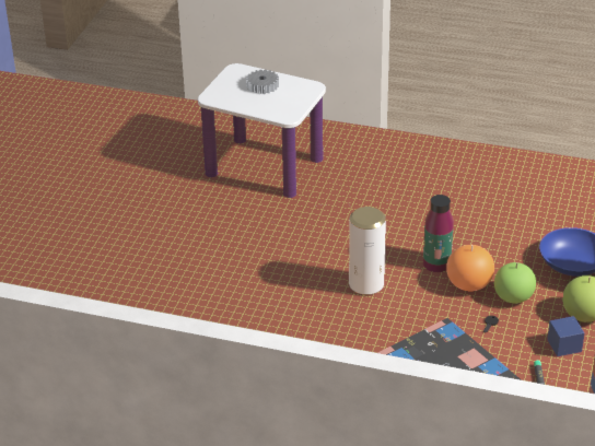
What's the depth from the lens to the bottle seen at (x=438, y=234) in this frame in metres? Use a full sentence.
The range from the camera to the bottle seen at (x=438, y=234) is 2.22 metres.
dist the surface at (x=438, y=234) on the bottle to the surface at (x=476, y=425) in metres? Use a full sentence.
The distance from the surface at (x=438, y=234) on the bottle to the surface at (x=476, y=425) is 0.9 metres.
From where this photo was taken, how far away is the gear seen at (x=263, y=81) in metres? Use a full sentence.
The gear seen at (x=263, y=81) is at a depth of 2.4 metres.
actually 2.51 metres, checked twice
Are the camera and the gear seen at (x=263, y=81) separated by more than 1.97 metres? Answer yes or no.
yes
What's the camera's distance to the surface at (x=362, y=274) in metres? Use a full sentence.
The scene depth at the surface at (x=362, y=274) is 2.29 metres.
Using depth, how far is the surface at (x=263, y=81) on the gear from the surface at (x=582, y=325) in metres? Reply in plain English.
Straight-line distance, the surface at (x=263, y=81) on the gear to the surface at (x=582, y=325): 0.69 metres.
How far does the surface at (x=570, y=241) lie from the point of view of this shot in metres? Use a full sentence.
Seen from the camera, the surface at (x=570, y=241) lies at a depth of 2.4 metres.
